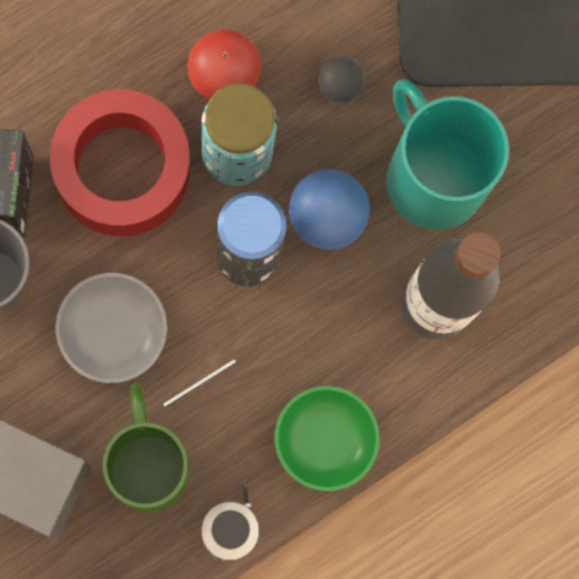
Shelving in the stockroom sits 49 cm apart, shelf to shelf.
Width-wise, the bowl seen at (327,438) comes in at 8 cm.
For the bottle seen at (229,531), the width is 4 cm.
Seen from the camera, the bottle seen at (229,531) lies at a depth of 134 cm.
